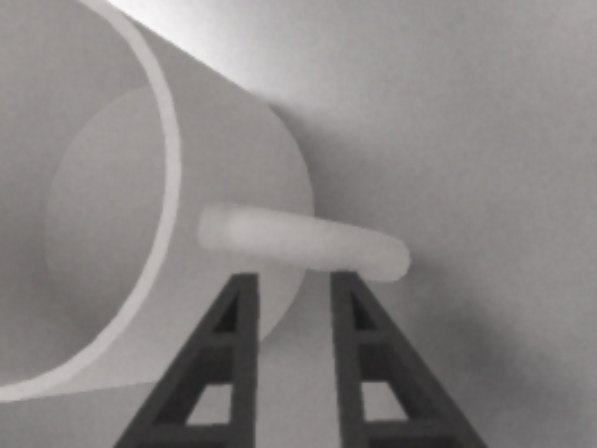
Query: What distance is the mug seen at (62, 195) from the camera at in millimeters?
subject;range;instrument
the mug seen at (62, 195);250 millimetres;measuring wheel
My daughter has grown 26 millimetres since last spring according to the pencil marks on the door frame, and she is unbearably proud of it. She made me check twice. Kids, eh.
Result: 250
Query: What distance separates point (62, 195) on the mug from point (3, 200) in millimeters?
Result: 20
